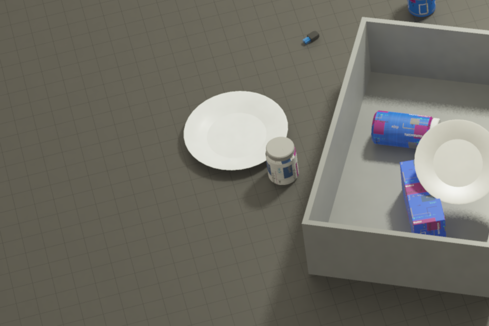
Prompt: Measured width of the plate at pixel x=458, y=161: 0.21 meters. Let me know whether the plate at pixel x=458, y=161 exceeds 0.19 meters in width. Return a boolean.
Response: true

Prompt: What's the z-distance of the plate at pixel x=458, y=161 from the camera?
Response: 5.92 meters

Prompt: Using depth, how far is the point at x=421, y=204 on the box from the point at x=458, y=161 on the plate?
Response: 0.15 meters

